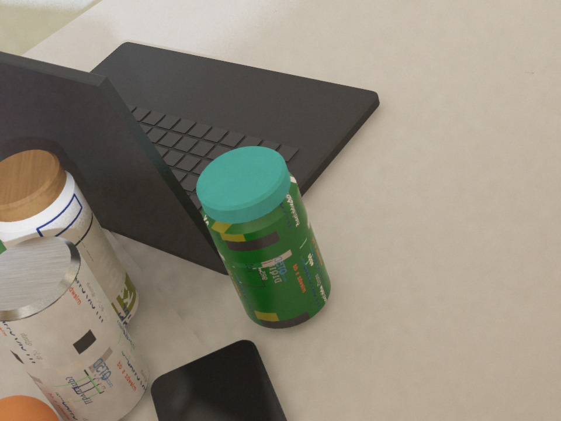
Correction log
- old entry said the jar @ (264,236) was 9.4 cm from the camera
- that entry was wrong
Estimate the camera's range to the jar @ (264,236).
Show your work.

Actual size ~ 6.1 cm
Endpoints: (221, 257), (308, 217)
Size in the image = sqrt((308 - 221)**2 + (257 - 217)**2) = 96 px
Focal length ~ 900 px
Depth = focal length * actual size / size in the image = 900 * 6.1 / 96 = 57.2 cm
